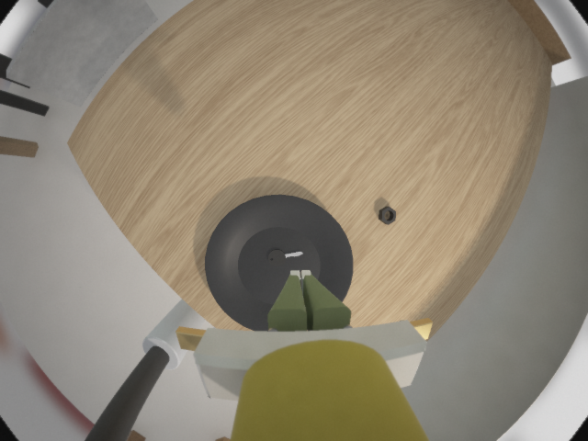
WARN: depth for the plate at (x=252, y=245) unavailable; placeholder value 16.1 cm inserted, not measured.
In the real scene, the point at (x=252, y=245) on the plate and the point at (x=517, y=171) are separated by 67.8 cm, point to point.
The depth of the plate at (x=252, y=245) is 33.2 cm.
